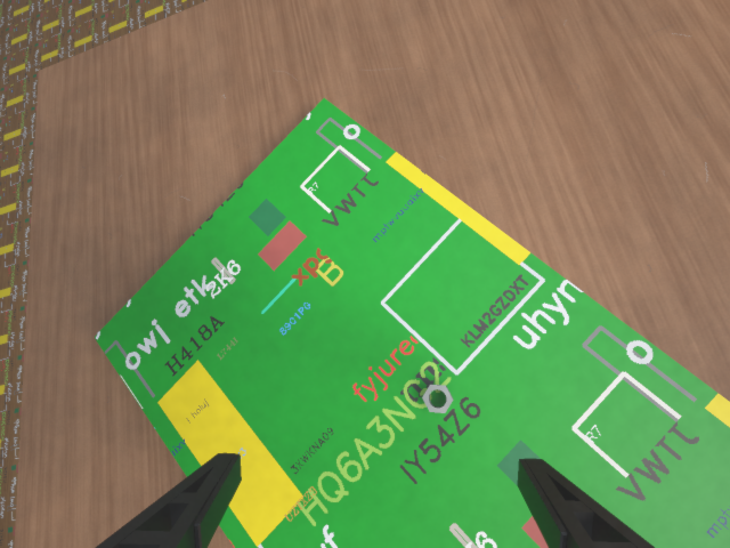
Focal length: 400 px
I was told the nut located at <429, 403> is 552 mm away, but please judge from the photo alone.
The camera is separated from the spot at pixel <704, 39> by 171 mm.
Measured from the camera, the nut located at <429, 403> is 146 mm away.
